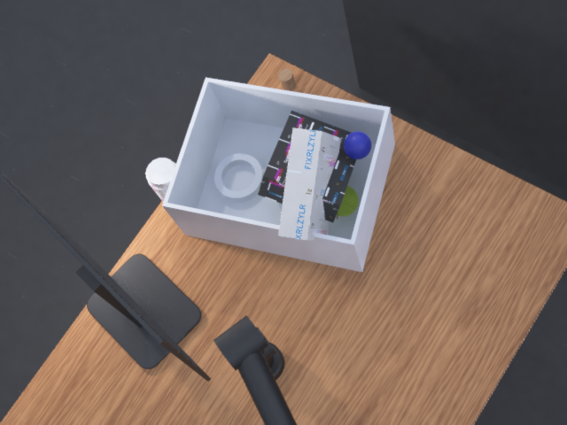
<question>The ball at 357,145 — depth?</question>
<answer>179 centimetres</answer>
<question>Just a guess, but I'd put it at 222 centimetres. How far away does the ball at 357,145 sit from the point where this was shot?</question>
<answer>179 centimetres</answer>
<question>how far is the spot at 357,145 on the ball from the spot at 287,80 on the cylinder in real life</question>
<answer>31 centimetres</answer>
